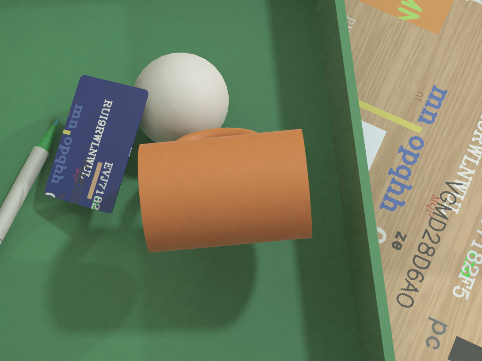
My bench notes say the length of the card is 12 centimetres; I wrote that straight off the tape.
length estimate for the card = 12 centimetres
